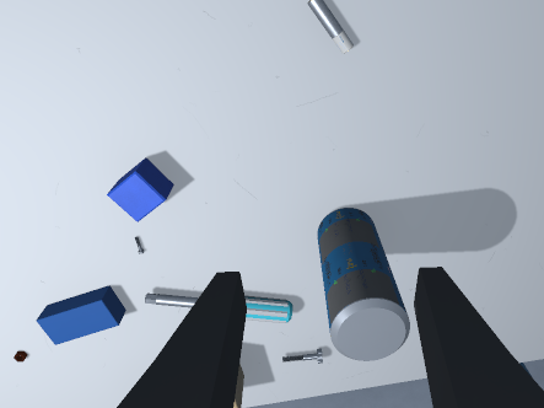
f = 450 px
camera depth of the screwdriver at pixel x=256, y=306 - 42.9 centimetres
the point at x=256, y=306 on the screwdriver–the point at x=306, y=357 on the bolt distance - 8.8 centimetres
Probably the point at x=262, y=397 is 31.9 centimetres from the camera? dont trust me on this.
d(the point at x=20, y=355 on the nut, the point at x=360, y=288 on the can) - 36.3 centimetres
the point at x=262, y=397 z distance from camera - 50.8 centimetres
